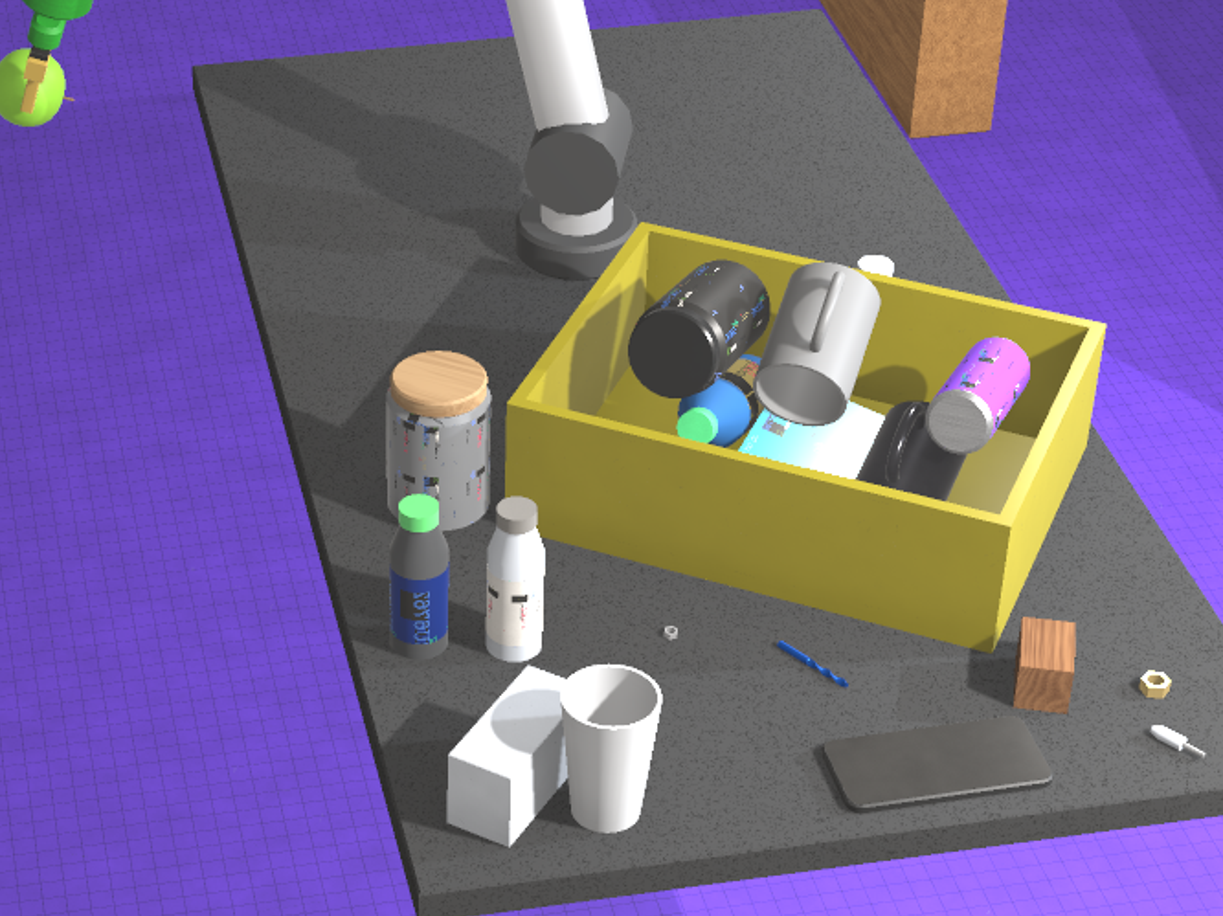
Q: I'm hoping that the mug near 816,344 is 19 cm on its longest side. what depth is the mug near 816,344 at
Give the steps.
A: Real size: about 13.8 cm
Edges: (790, 422), (842, 267)
Size in pixels = sqrt((842 - 790)^2 + (422 - 267)^2) = 163 px
Focal length: about 2960 px
Distance = focal length * real size / size in pixels = 2960 * 13.8 / 163 = 250.6 cm
